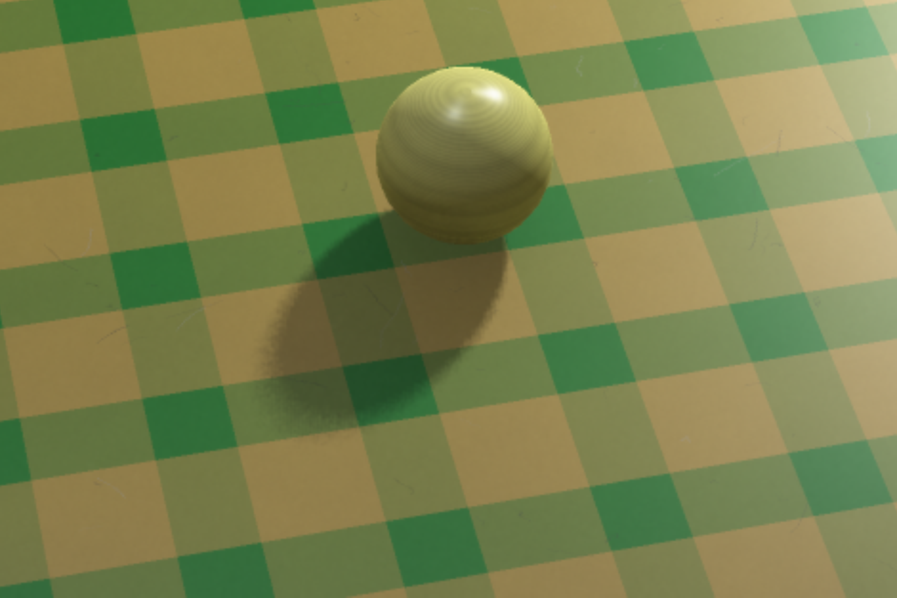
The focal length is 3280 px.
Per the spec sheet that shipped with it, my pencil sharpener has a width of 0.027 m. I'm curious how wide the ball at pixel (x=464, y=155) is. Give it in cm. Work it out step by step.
Depth ≈ 72.6 cm
Edges: (376, 155), (552, 155)
Apparent size = 552 − 376 = 176 px
Real size = depth × apparent size ÷ focal length = 72.6 × 176 ÷ 3280 = 3.9 cm
